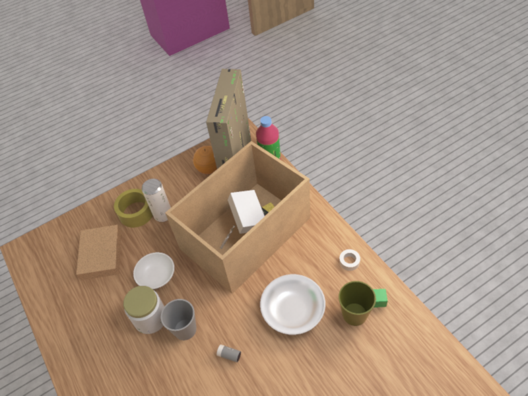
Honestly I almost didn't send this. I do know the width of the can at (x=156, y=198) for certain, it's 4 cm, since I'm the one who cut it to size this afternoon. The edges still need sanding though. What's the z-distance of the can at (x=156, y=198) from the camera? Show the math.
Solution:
True span = 4.0 cm (from the question)
Opposite edges: (148, 204), (166, 196)
Span in the image = sqrt((166 - 148)^2 + (204 - 196)^2) = 20 px
Focal length ≈ 520 px
Depth = focal length * true span / span in the image = 520 * 4.0 / 20 = 104.0 cm
